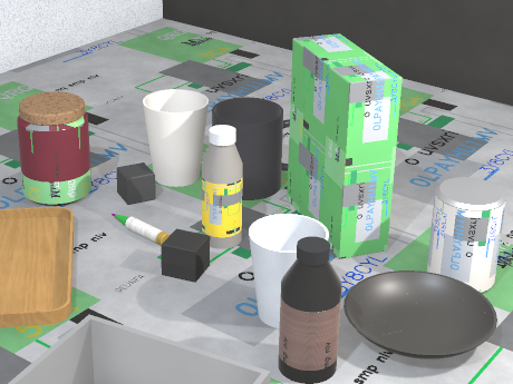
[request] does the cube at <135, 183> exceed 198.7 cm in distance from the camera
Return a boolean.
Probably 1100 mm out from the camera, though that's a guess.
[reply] false
